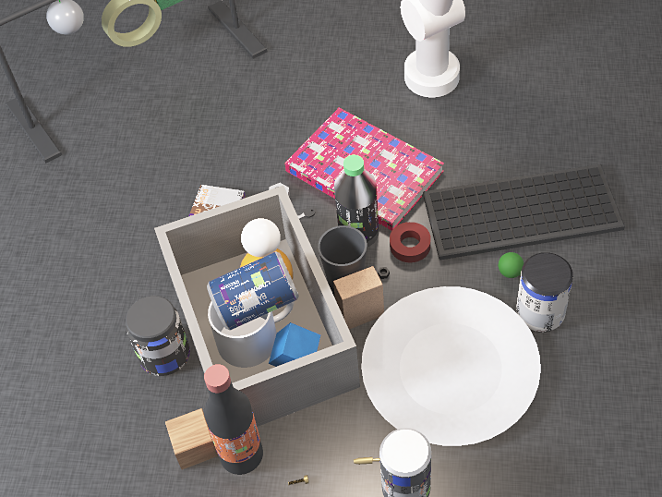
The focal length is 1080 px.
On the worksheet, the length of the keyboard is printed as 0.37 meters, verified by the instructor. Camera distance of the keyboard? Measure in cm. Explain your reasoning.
True size = 37.0 cm (from the question)
Endpoints: (430, 225), (612, 196)
Apparent size = sqrt((612 - 430)^2 + (225 - 196)^2) = 184 px
Distance from the camera = focal length * true size / apparent size = 1080 * 37.0 / 184 = 217.2 cm
